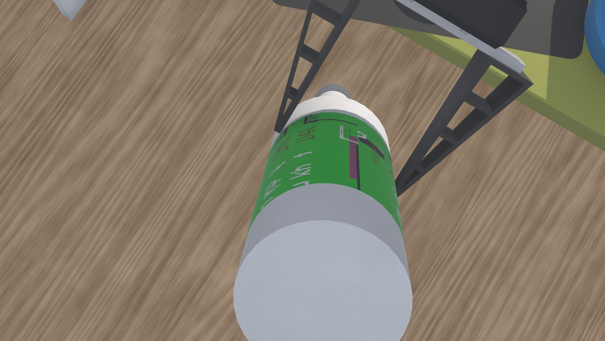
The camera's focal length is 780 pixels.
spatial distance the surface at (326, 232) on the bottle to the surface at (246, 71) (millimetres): 1119
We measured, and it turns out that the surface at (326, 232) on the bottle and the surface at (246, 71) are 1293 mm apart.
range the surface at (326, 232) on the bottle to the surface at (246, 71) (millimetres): 1293
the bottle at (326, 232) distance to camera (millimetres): 369
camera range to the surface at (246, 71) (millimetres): 1634
